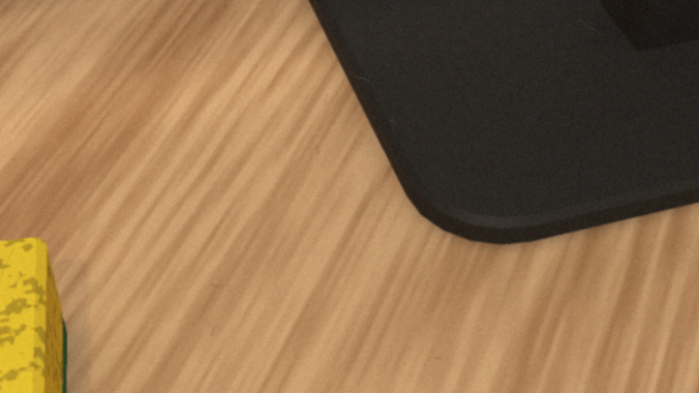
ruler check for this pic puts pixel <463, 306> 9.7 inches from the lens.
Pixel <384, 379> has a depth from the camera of 9.2 inches.
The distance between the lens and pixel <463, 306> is 9.7 inches.
